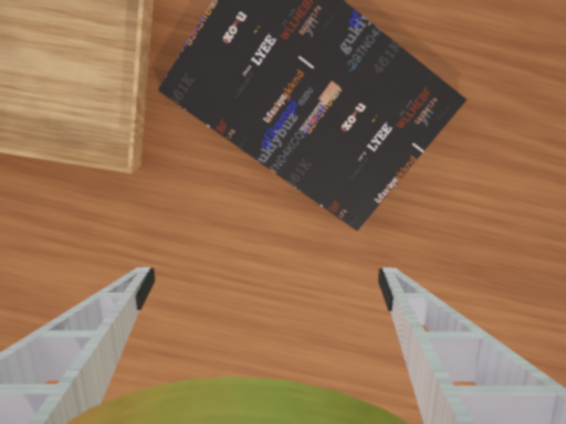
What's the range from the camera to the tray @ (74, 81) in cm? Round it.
44 centimeters
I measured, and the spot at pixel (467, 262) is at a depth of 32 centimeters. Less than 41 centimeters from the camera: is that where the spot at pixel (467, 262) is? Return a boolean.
true
